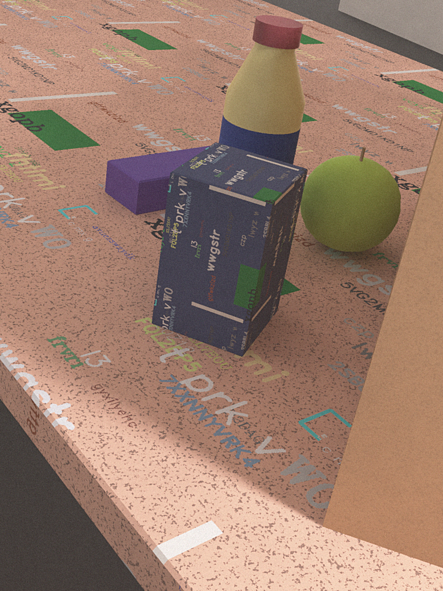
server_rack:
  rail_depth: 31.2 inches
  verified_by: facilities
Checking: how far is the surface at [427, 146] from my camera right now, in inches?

33.1 inches

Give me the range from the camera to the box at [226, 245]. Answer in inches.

17.1 inches

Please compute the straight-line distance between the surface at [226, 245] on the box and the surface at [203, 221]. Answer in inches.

0.7 inches

